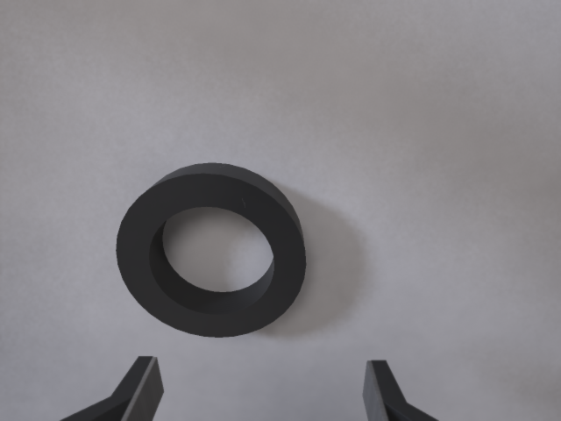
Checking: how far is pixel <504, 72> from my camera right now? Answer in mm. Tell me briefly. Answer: I'd estimate 175 mm.
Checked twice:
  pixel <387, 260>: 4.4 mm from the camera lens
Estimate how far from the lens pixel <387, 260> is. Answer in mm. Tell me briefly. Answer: Roughly 220 mm. The 4.4 mm figure must have the wrong number or unit.
